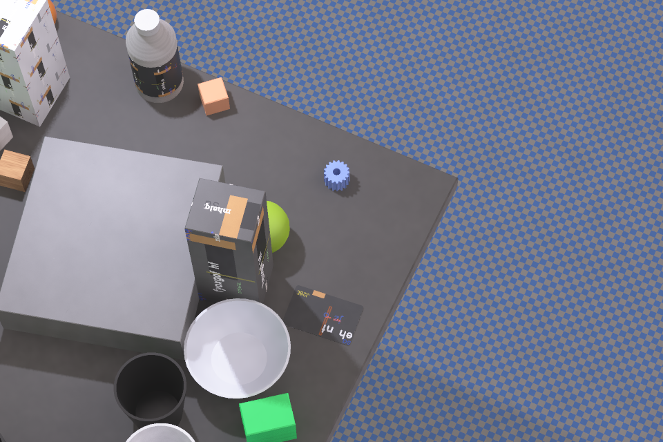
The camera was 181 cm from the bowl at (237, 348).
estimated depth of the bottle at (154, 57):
185 cm
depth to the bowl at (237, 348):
181 cm
